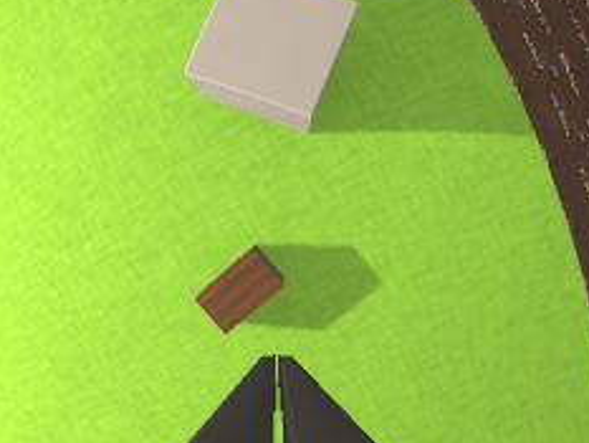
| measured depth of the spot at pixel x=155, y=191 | 22.3 centimeters. |
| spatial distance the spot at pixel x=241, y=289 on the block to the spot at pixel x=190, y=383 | 6.9 centimeters. |
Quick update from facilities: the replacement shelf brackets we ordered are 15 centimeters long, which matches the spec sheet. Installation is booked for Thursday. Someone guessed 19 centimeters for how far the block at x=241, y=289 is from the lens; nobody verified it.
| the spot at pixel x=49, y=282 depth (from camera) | 22.5 centimeters. |
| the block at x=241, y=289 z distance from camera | 20.6 centimeters. |
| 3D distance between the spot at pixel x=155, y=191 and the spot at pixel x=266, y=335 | 9.4 centimeters. |
